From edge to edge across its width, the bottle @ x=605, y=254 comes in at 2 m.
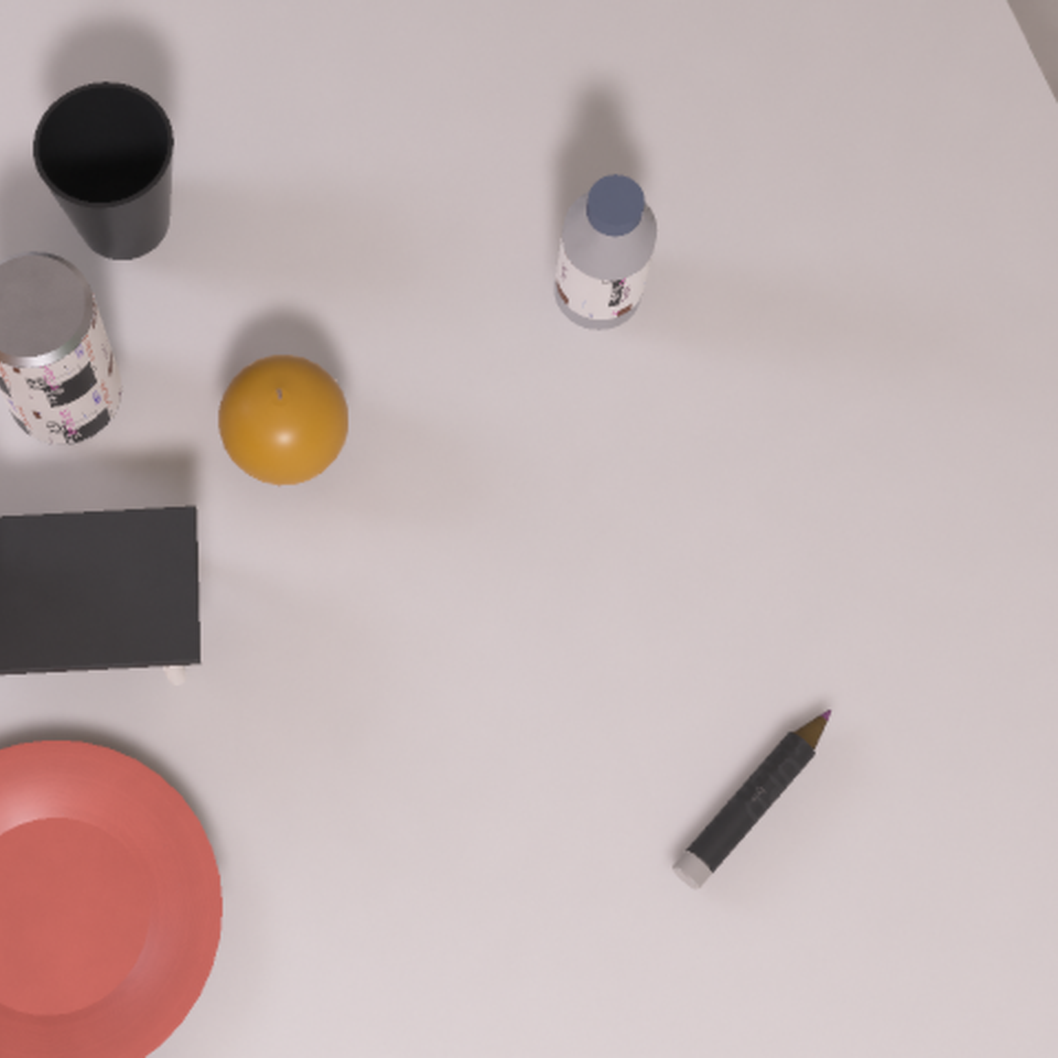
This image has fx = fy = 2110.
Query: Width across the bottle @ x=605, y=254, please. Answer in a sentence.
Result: It looks closer to 2 inches, so I'd double-check that 2 m.
